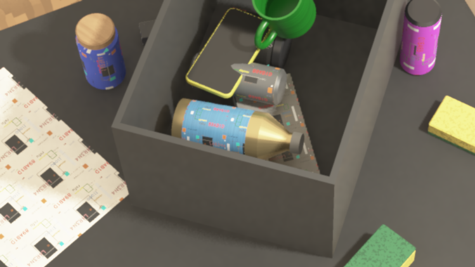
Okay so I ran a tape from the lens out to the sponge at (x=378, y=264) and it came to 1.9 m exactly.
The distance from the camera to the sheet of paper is 2 m.
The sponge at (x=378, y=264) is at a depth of 1.9 m.
